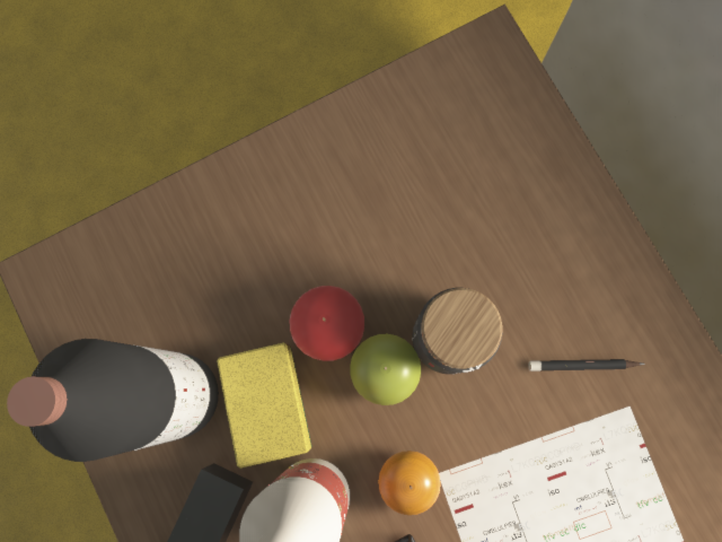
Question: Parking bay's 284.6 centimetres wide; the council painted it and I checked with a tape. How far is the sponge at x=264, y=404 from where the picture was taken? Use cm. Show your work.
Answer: Real size: about 7.4 cm
Edges: (227, 412), (300, 397)
Apparent size = sqrt((300 - 227)^2 + (412 - 397)^2) = 75 px
Focal length: about 700 px
Distance from the camera = focal length * real size / apparent size = 700 * 7.4 / 75 = 69.1 cm
